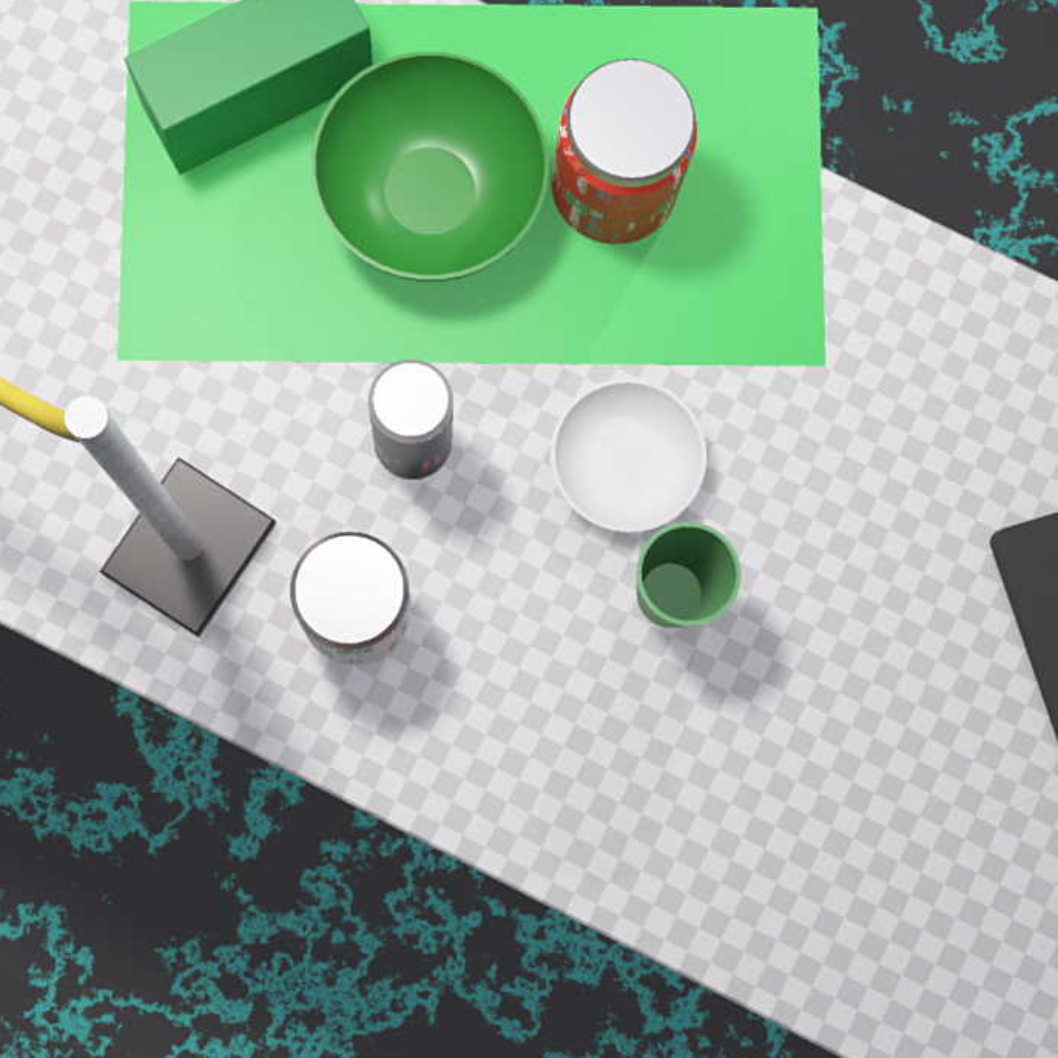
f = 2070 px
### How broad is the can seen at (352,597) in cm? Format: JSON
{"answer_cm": 7}

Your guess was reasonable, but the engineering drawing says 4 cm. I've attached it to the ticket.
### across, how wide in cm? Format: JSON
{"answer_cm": 4}

